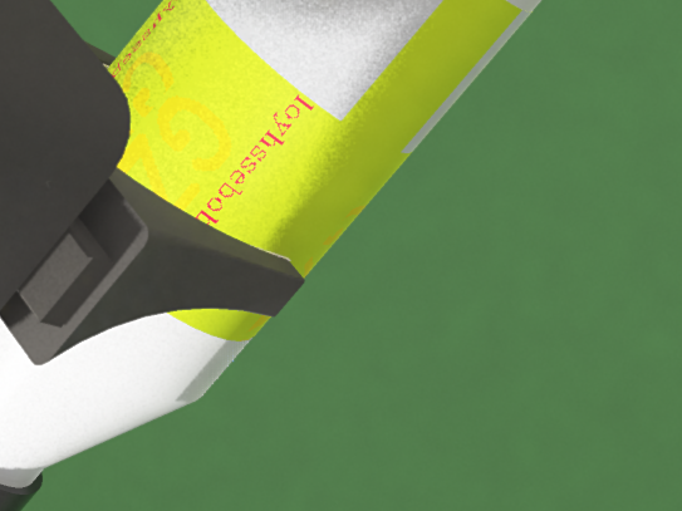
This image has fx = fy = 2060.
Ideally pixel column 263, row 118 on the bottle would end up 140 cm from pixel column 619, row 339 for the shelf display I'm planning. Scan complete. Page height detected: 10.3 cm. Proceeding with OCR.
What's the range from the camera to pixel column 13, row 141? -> 29.7 cm.
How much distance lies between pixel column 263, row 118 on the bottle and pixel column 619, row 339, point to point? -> 114 cm.
